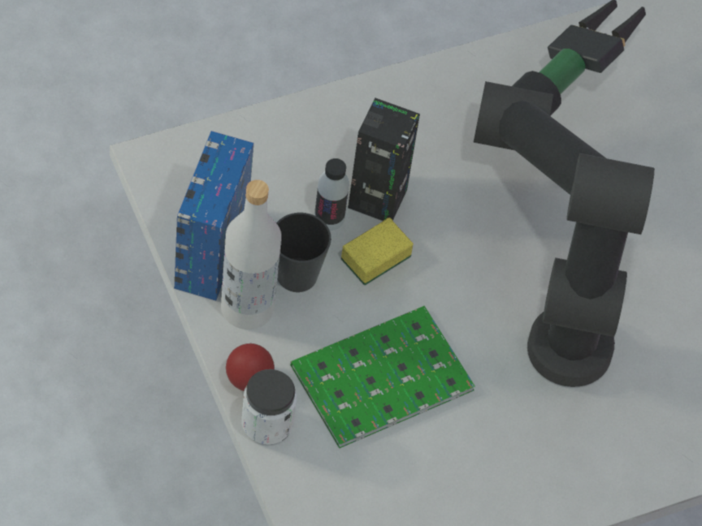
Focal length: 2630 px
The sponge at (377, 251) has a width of 0.06 metres.
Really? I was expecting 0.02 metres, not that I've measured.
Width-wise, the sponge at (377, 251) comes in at 0.06 metres.
